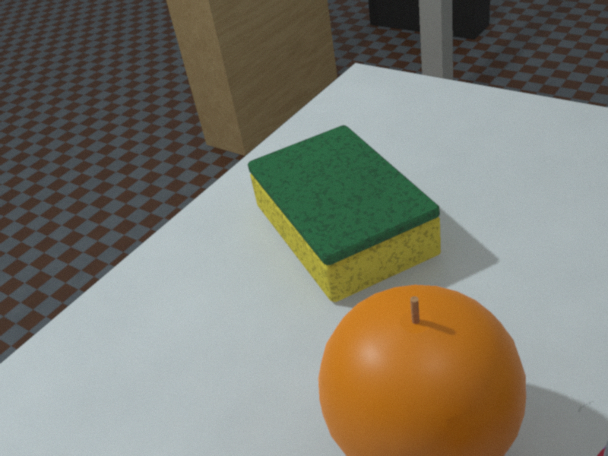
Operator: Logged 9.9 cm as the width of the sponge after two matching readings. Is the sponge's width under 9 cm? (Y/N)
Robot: N.
